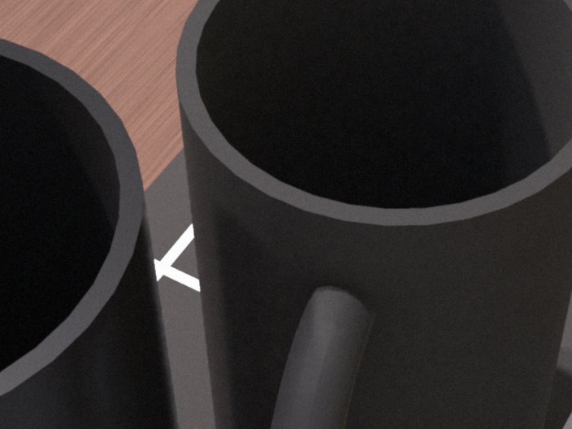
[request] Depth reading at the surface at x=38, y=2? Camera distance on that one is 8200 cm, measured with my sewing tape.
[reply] 8200 cm can't be right. It looks like about 38.5 cm.
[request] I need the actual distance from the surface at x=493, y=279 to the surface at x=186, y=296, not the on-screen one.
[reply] 12 cm
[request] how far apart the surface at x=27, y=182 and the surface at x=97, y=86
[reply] 13.2 cm
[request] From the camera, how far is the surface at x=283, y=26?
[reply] 24.9 cm
